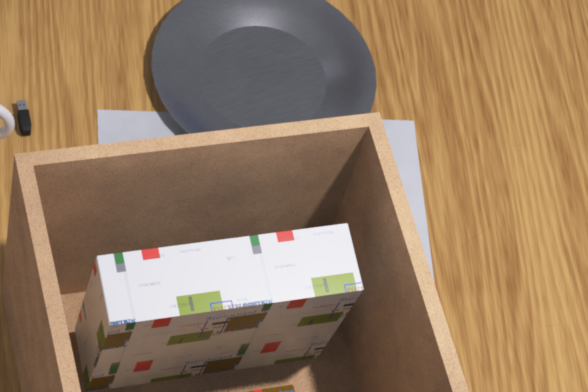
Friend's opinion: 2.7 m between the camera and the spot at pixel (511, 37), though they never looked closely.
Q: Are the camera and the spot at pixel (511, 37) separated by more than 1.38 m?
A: Yes.
